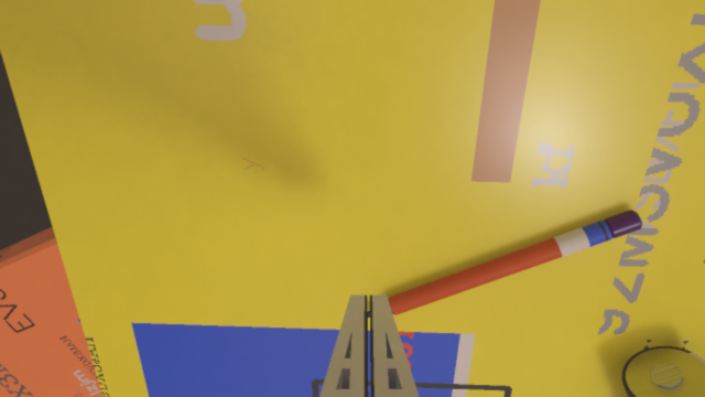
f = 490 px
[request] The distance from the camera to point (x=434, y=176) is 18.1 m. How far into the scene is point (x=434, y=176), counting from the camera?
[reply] Roughly 18.1 centimeters. The 18.1 m figure must have the wrong number or unit.
